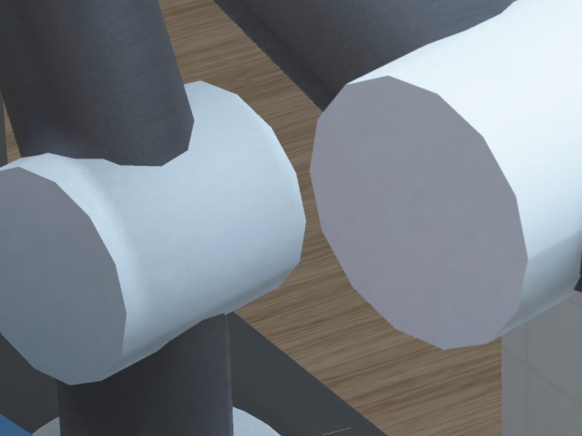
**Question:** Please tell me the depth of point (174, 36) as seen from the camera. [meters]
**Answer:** 3.841

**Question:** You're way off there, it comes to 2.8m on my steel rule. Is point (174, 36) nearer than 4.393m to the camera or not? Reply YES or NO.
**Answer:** YES

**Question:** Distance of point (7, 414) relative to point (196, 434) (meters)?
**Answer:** 0.12

